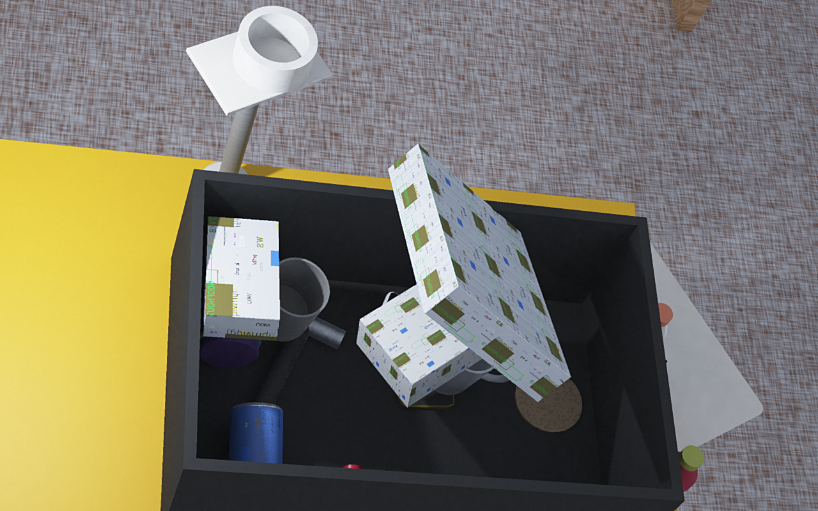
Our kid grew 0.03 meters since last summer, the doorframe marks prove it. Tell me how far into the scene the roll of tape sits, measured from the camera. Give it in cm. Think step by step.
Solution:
True span: about 9.6 cm
Edge pixels: (237, 37), (312, 62)
Span in pixels = sqrt((312 - 237)^2 + (62 - 37)^2) = 79 px
Focal length: about 1610 px
Depth = focal length * true span / span in pixels = 1610 * 9.6 / 79 = 195.6 cm
